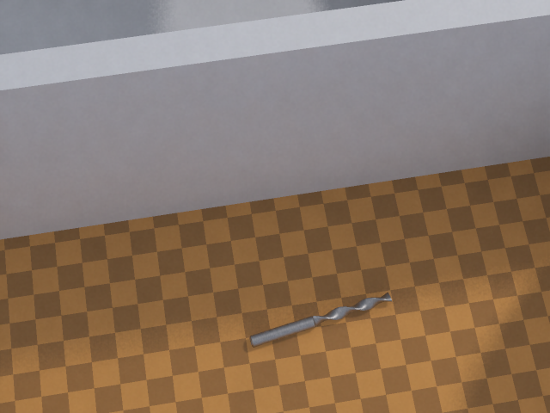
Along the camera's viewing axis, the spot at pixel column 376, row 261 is 34.1 cm out.
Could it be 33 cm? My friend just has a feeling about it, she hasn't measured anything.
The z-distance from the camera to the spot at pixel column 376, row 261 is 34.1 cm.
